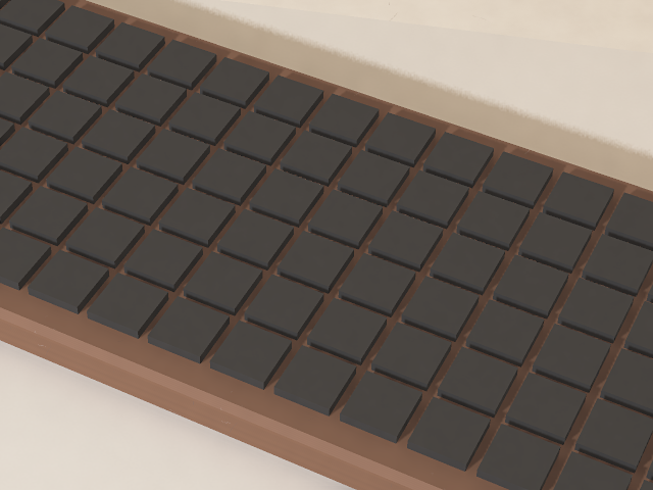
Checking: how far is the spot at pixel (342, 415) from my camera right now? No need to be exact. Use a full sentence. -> The range from the camera to the spot at pixel (342, 415) is 41 centimetres.
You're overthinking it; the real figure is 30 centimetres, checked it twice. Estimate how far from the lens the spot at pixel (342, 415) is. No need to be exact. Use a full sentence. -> The camera is separated from the spot at pixel (342, 415) by 30 centimetres.
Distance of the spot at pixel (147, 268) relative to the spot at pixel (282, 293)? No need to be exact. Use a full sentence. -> Measured in 3D, the distance from the spot at pixel (282, 293) to the spot at pixel (147, 268) is 3 centimetres.
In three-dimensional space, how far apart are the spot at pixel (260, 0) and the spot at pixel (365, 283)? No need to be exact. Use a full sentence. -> A straight line from the spot at pixel (260, 0) to the spot at pixel (365, 283) would be 124 centimetres long.
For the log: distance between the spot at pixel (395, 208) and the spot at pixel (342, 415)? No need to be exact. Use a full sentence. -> The straight-line distance between the spot at pixel (395, 208) and the spot at pixel (342, 415) is 6 centimetres.
